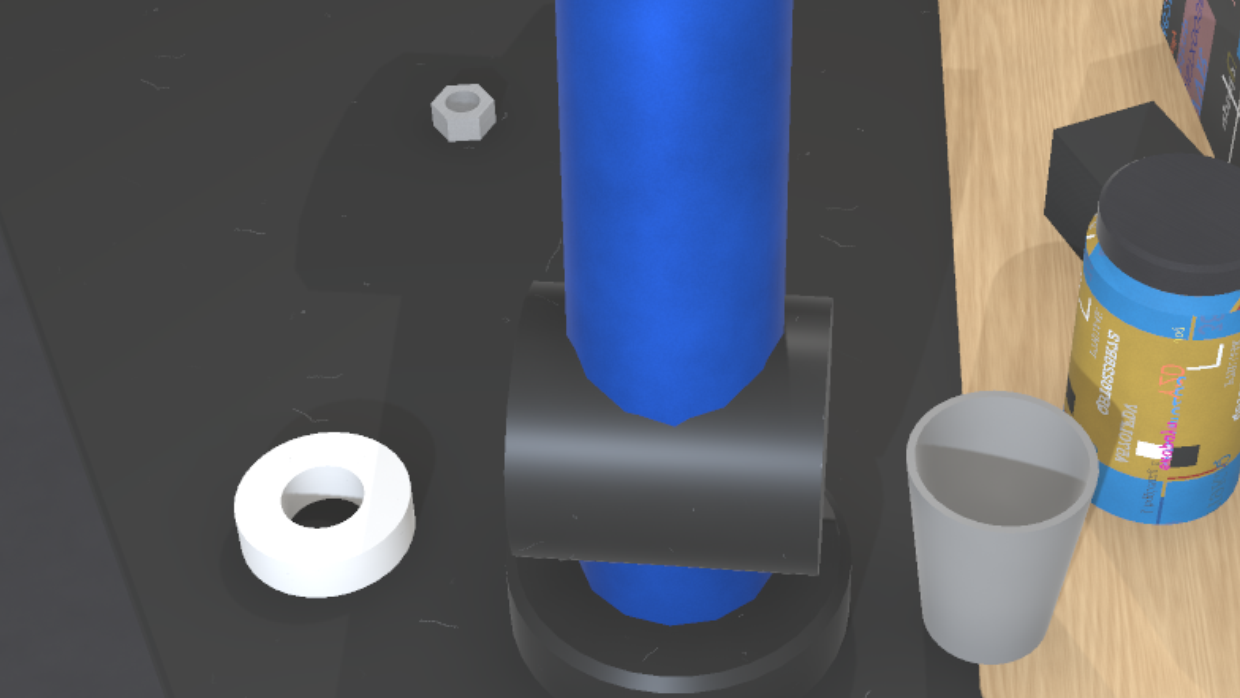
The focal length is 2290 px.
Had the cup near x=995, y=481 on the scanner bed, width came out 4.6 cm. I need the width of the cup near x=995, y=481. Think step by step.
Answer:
Real size ≈ 4.6 cm (from the question)
No estimate is needed, so the answer is 4.6 cm.
